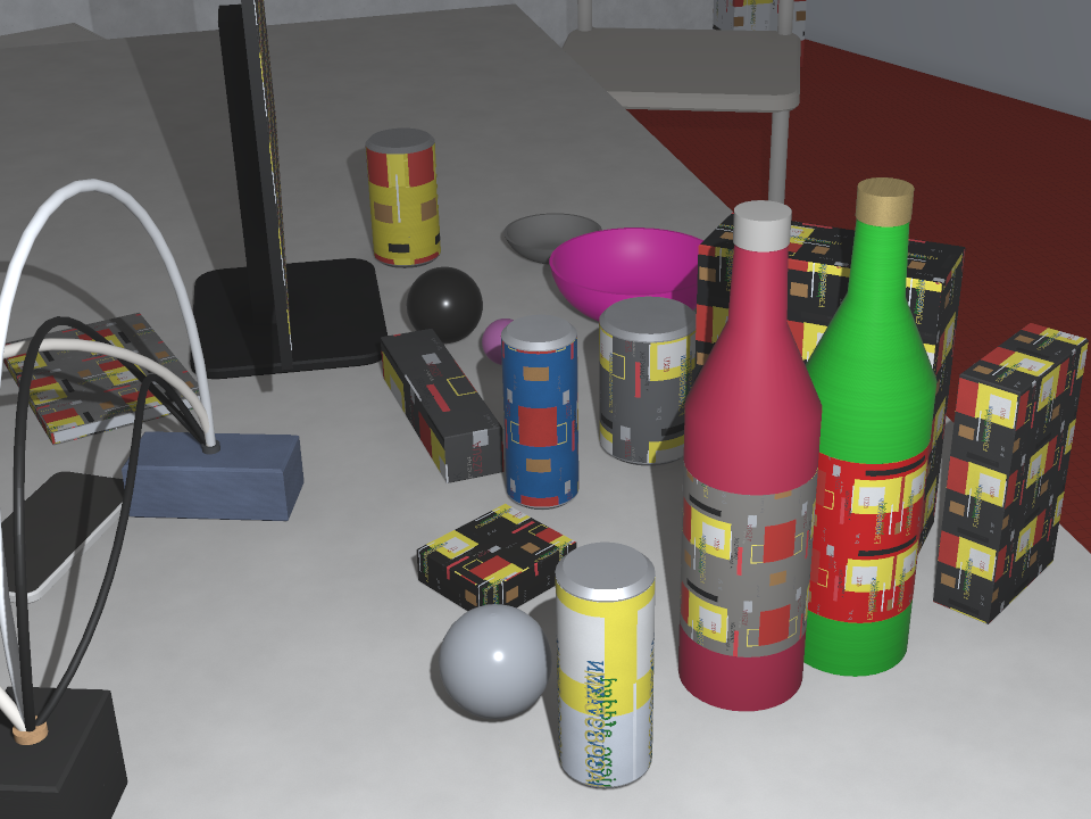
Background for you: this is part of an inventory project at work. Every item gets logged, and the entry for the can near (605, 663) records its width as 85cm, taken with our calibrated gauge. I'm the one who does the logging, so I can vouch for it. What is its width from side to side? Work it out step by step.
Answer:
85cm can't be right, so I'll go by the picture.
Distance from the camera ≈ 84.5 cm
Endpoints: (557, 665), (652, 665)
Span in pixels = 652 − 557 = 95 px
Focal length ≈ 1570 px
Real span = distance from the camera × span in pixels / focal length = 84.5 × 95 / 1570 = 5.1 cm
